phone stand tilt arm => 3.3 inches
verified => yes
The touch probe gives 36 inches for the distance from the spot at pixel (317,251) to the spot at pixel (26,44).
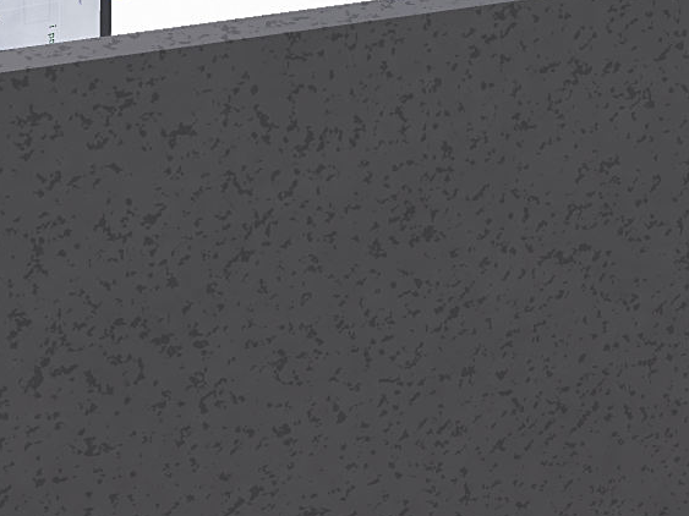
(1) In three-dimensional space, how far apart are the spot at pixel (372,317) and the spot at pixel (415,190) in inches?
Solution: About 3.4 inches.
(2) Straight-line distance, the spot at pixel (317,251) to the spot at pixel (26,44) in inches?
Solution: 36 inches.
